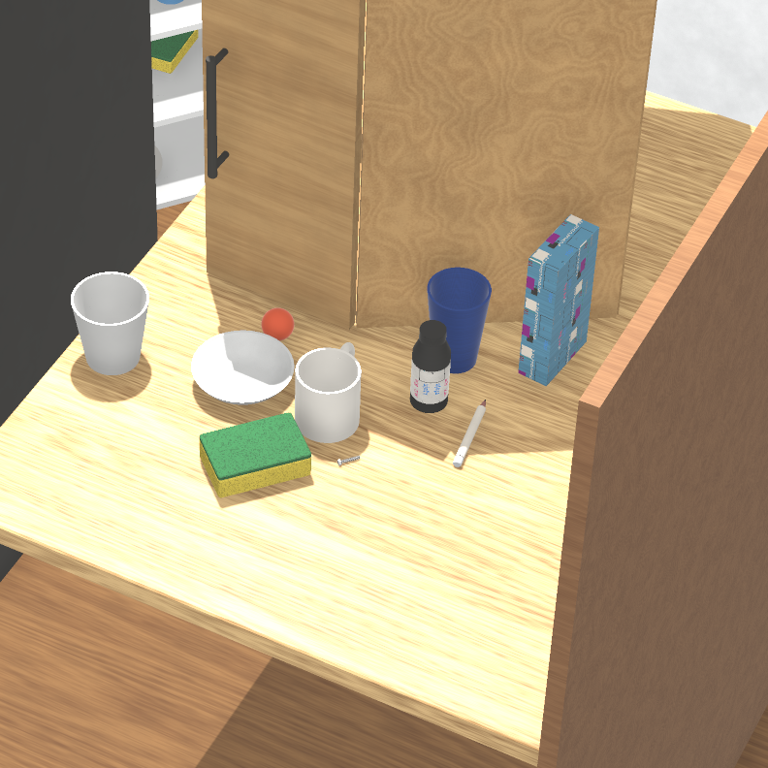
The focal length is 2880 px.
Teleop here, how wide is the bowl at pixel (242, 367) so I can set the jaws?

around 0.4 ft

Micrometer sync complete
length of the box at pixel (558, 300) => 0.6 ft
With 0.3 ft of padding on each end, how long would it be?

1.2 ft

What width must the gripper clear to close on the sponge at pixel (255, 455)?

around 0.2 ft

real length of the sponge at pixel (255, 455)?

around 0.3 ft

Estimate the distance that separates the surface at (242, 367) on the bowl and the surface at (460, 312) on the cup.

around 0.8 ft

